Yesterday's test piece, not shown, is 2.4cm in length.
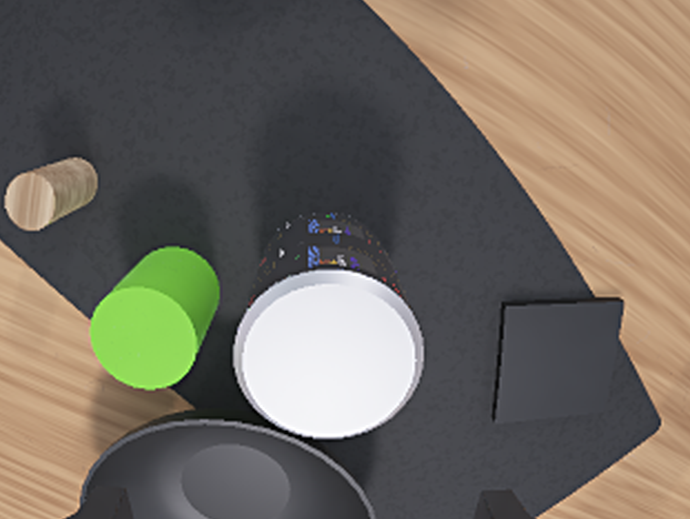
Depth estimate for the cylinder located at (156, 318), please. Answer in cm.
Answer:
23.1cm.
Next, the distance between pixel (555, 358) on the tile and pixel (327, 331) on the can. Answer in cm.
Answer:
19.1cm.
